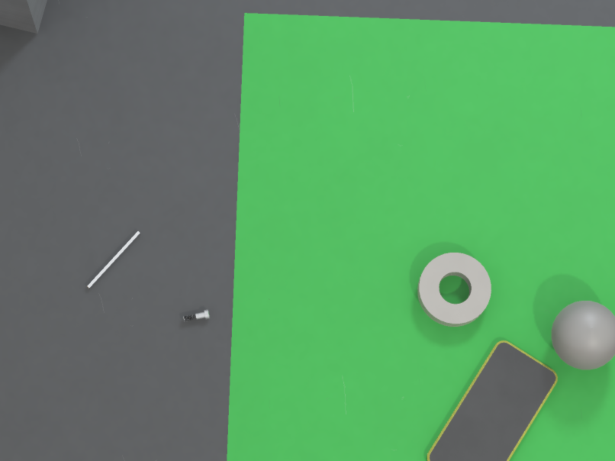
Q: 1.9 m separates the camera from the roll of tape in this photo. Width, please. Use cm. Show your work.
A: Depth = 190.0 cm (given)
Endpoints: (422, 273), (486, 305)
Size in the image = sqrt((486 - 422)**2 + (305 - 273)**2) = 72 px
Focal length ~ 2040 px
True size = depth * size in the image / focal length = 190.0 * 72 / 2040 = 6.7 cm
